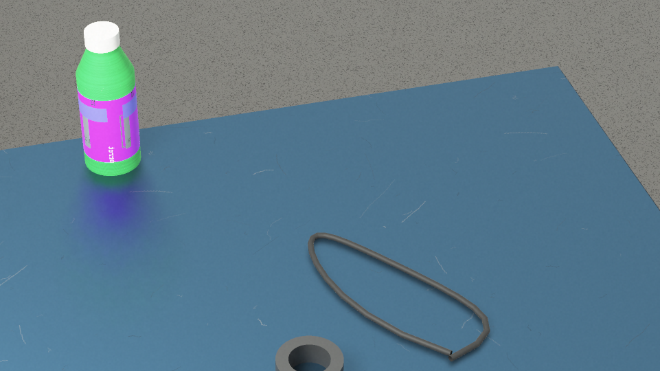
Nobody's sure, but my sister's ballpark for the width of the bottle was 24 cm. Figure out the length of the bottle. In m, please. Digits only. 0.14
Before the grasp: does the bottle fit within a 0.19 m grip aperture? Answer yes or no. yes
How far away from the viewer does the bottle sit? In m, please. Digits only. 1.33
